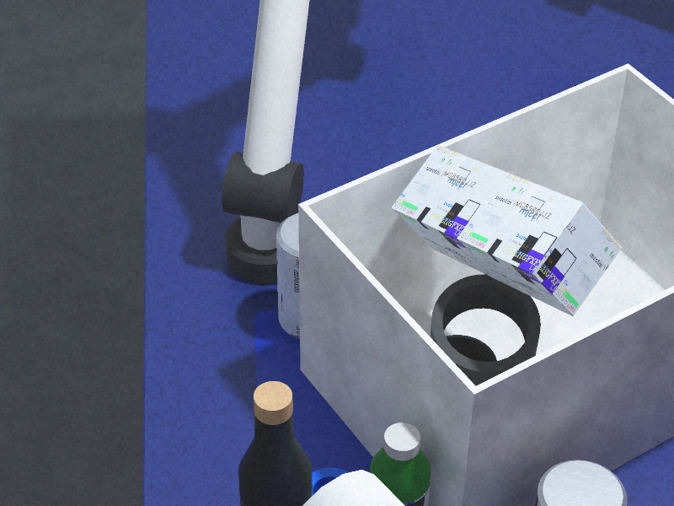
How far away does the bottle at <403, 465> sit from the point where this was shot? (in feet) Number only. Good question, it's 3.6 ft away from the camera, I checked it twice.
3.6
